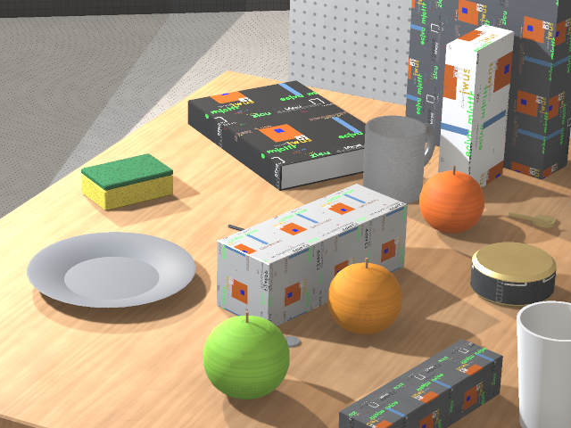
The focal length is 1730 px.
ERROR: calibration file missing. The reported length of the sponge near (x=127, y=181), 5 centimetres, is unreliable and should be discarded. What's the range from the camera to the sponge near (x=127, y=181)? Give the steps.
True size ≈ 10.3 cm
Opposite edges: (82, 192), (172, 171)
Size in pixels = √((172 − 82)² + (192 − 171)²) = 92 px
Distance = focal length × true size ÷ size in pixels = 1730 × 10.3 ÷ 92 = 193.7 cm
